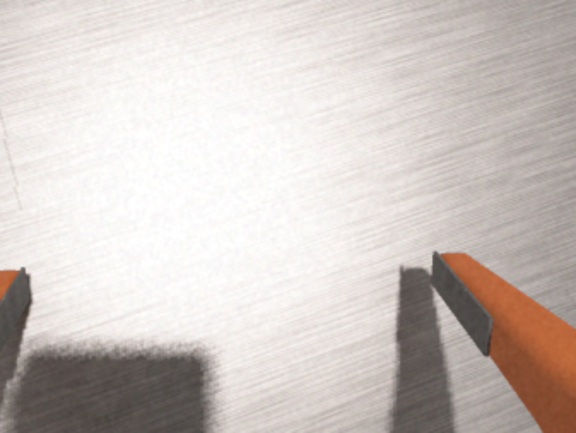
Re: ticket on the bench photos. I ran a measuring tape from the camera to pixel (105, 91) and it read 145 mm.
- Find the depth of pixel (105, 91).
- 145 mm
